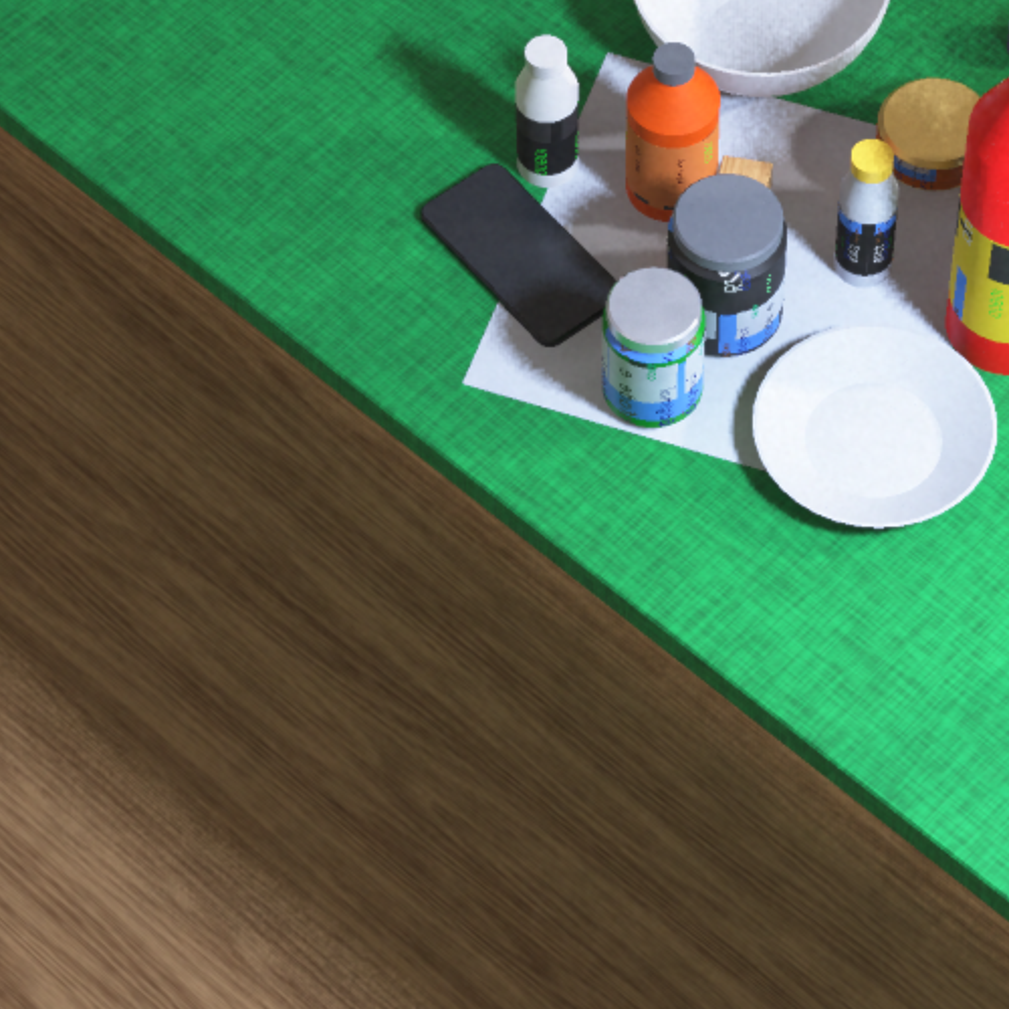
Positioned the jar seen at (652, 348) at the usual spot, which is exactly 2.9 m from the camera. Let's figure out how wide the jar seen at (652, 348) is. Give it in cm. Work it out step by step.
Depth ~ 290.0 cm, as given
Opposite edges: (602, 347), (703, 347)
Size in the image = 703 - 602 = 101 px
Focal length ~ 4180 px
Real size = depth * size in the image / focal length = 290.0 * 101 / 4180 = 7.0 cm
